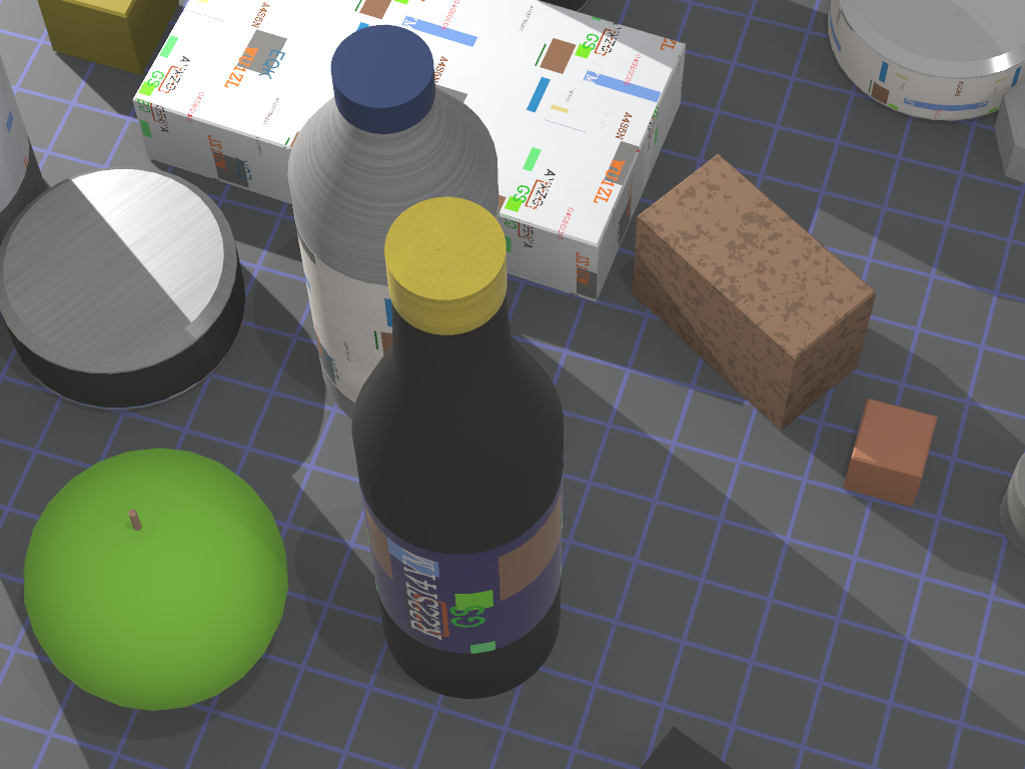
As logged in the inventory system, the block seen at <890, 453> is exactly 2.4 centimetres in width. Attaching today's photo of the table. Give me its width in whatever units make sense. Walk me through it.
True size = 2.4 cm (given)
Answer: 2.4 cm
